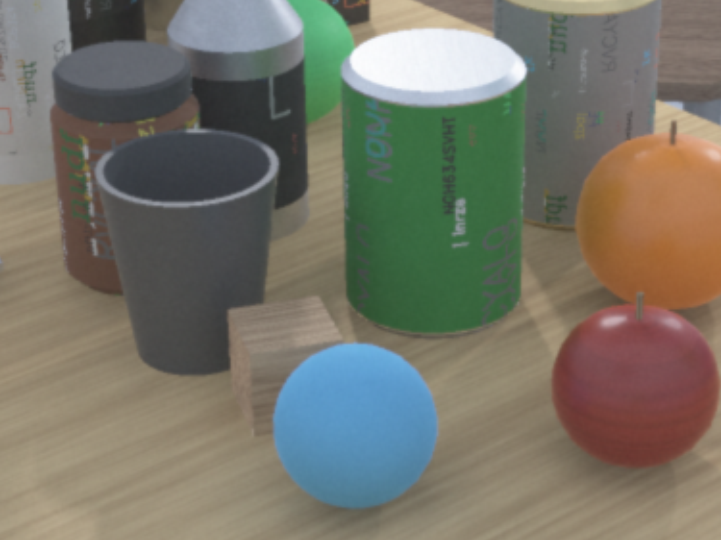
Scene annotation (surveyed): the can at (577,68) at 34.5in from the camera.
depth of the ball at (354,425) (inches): 27.3
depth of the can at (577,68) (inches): 34.5
